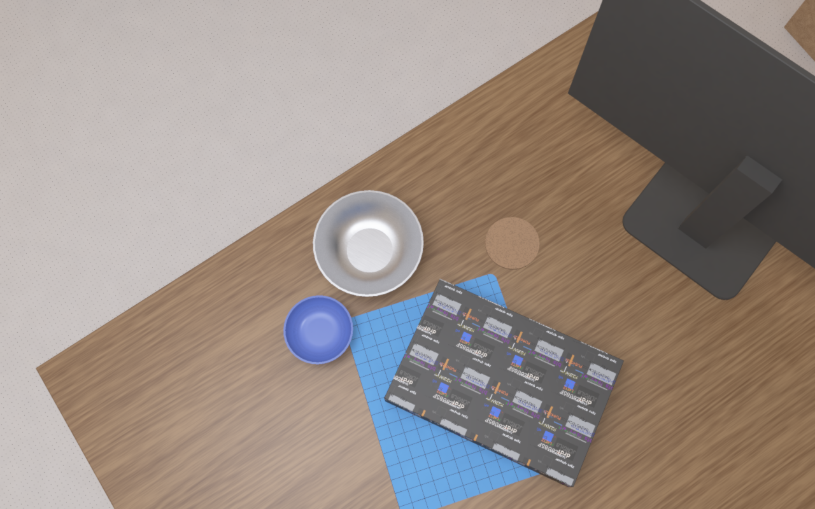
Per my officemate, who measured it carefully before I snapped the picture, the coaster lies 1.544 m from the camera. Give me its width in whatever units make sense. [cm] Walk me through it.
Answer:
Distance from the camera: about 154.4 cm (as stated)
Opposite edges: (485, 243), (538, 243)
Span in pixels = 538 - 485 = 53 px
Focal length: about 850 px
Physical span = distance from the camera * span in pixels / focal length = 154.4 * 53 / 850 = 9.6 cm
